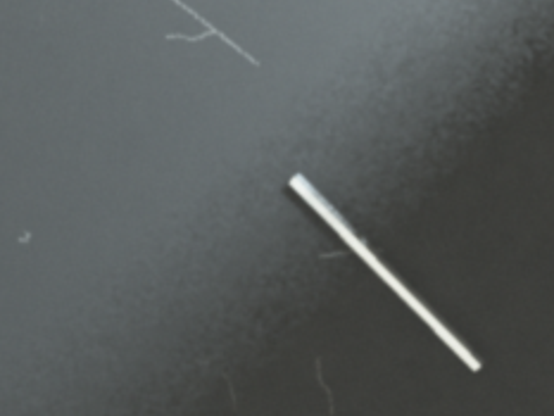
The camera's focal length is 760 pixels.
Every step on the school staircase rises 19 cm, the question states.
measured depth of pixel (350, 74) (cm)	19
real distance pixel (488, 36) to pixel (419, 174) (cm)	4
